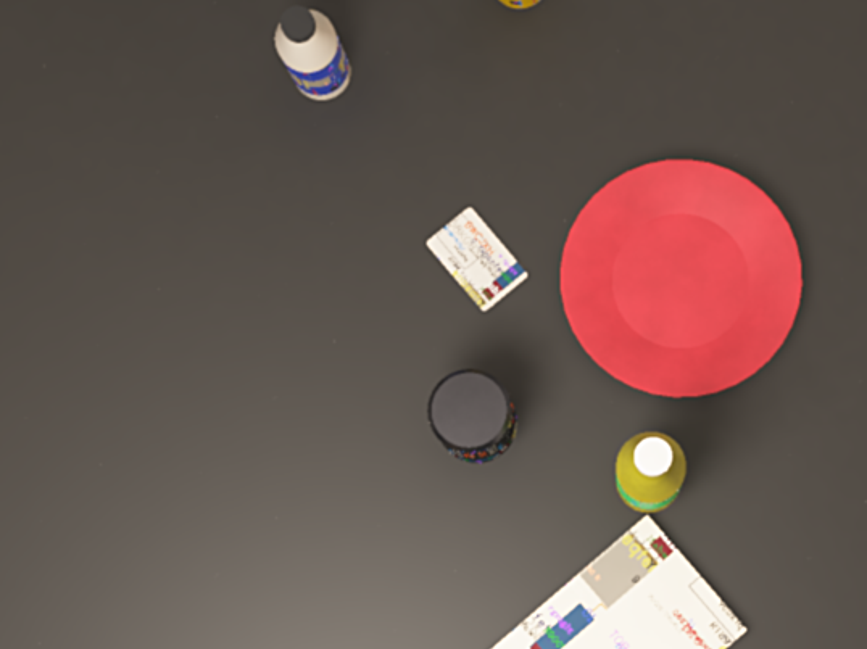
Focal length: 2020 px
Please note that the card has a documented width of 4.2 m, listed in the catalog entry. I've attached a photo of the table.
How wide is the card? 4.2 m can't be right. It looks like about 0.05 m.
